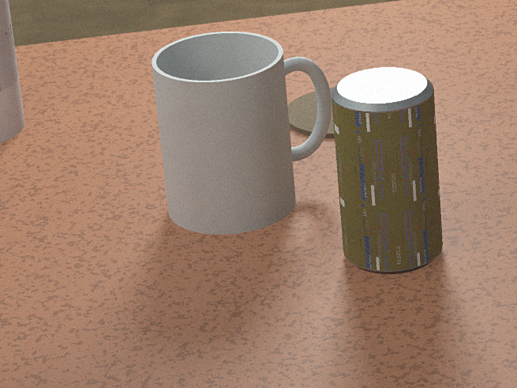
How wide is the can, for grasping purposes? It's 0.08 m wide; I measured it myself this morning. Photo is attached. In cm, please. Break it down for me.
Physical size ≈ 8.0 cm (from the question)
There's nothing to calculate: the width is 8.0 cm.
